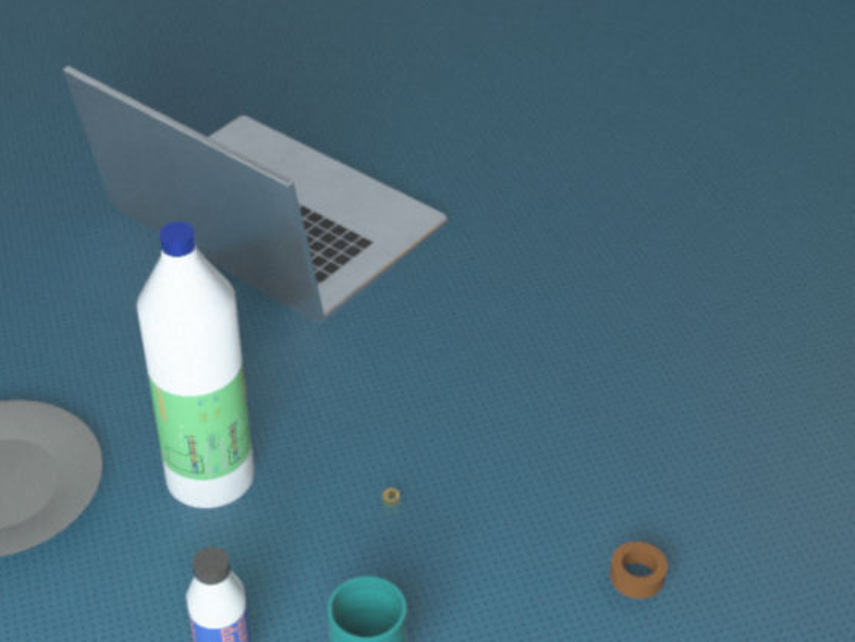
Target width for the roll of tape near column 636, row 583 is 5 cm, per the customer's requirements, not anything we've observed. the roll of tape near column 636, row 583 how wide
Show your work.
Depth: about 140.8 cm
Edges: (612, 565), (664, 574)
Span in pixels = sqrt((664 - 612)^2 + (574 - 565)^2) = 53 px
Focal length: about 1540 px
True span = depth * span in pixels / focal length = 140.8 * 53 / 1540 = 4.8 cm
